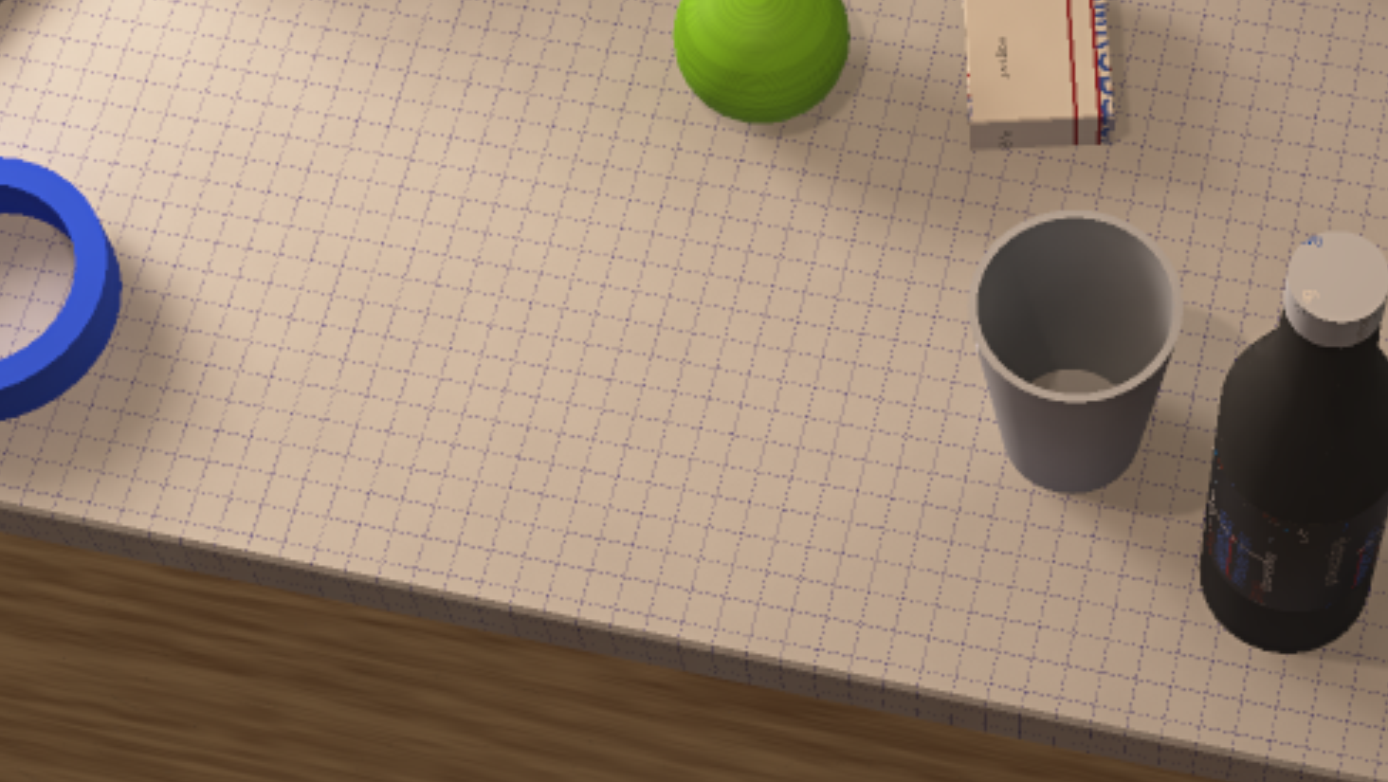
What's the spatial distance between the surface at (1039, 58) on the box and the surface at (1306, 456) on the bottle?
27.1 cm
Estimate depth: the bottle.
105 cm
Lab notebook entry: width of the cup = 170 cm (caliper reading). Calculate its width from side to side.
Roughly 7.1 cm. The 170 cm figure must have the wrong number or unit.
